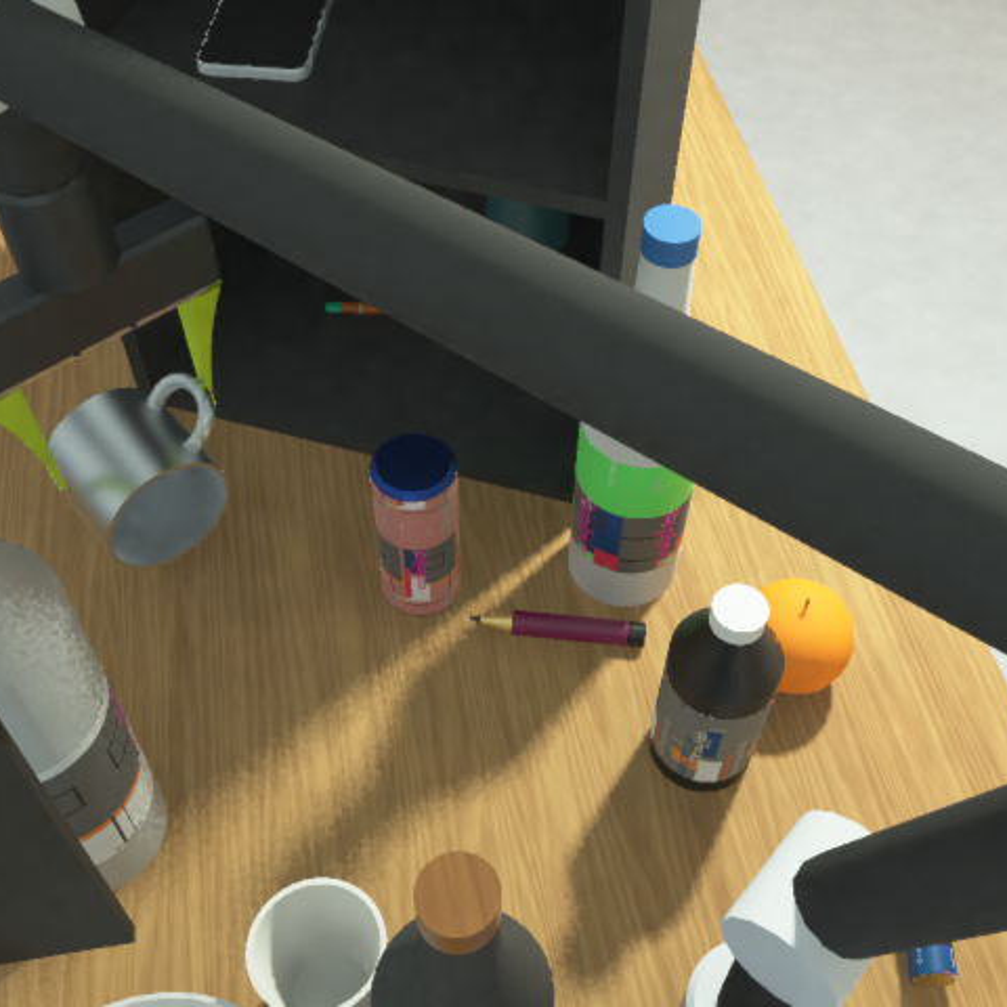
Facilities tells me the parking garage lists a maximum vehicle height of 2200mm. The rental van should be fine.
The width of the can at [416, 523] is 50mm.
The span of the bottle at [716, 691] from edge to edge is 61mm.
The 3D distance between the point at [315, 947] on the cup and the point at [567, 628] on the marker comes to 254mm.
